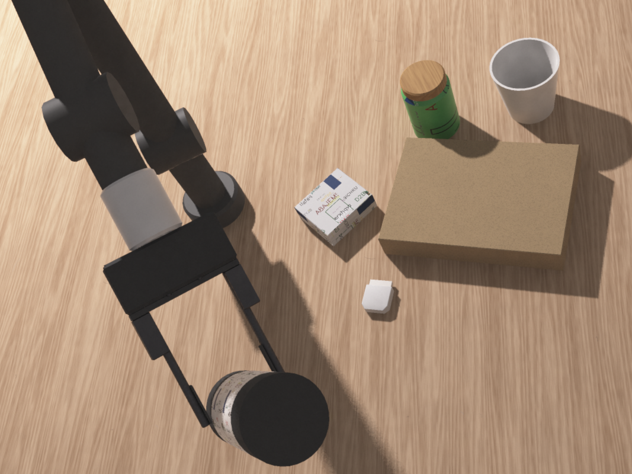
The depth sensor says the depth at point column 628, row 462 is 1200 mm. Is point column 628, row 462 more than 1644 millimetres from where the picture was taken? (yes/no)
No.
